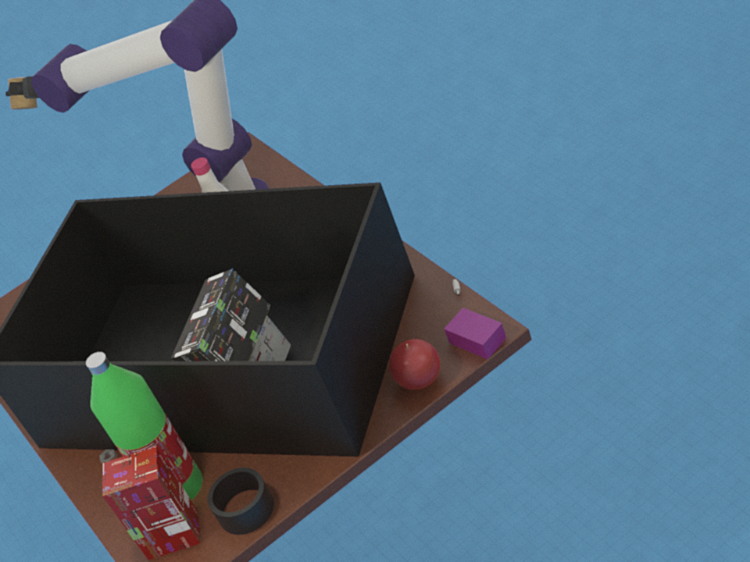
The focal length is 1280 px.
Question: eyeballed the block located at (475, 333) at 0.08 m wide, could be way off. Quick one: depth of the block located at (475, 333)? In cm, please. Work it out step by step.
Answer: Physical span ≈ 6.3 cm
Endpoints: (467, 350), (482, 315)
Span in the image = √((482 - 467)² + (350 - 315)²) = 38 px
Depth = focal length × physical span / span in the image = 1280 × 6.3 / 38 = 212.2 cm
